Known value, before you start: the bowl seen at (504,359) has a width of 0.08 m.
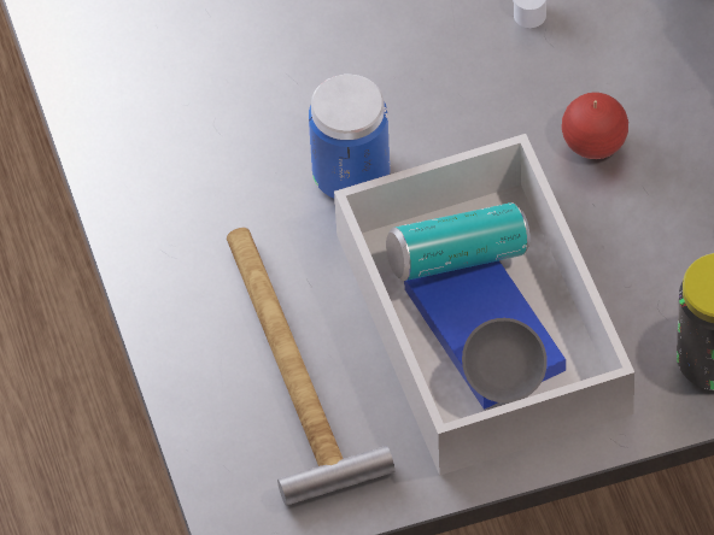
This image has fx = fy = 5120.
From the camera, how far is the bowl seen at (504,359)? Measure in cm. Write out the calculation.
Actual span ≈ 8.0 cm, as given
Edge pixels: (462, 360), (546, 360)
Span in the image = 546 - 462 = 84 px
Depth = focal length · actual span / span in the image = 5120 · 8.0 / 84 = 487.6 cm
